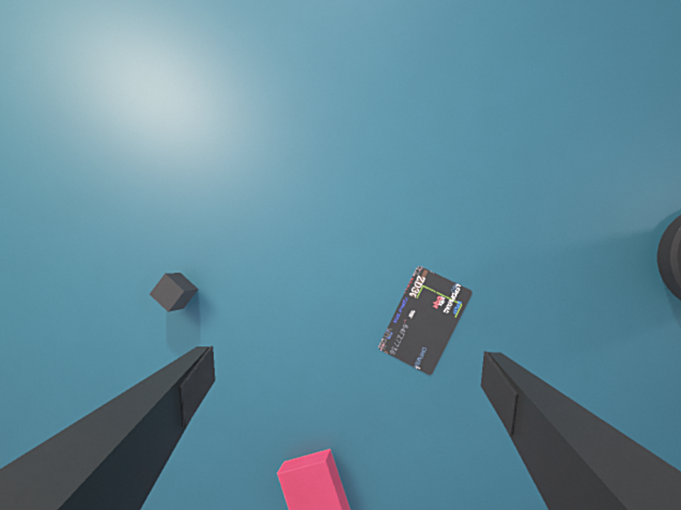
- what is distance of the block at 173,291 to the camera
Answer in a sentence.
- The block at 173,291 sits 14.7 inches from the camera.
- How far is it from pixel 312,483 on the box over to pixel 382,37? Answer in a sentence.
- Between pixel 312,483 on the box and pixel 382,37, the distance is 16.3 inches.
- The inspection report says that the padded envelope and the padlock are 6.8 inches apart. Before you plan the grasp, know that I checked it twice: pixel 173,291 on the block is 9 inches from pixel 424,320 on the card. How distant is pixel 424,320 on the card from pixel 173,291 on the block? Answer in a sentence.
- Pixel 173,291 on the block and pixel 424,320 on the card are 9 inches apart.
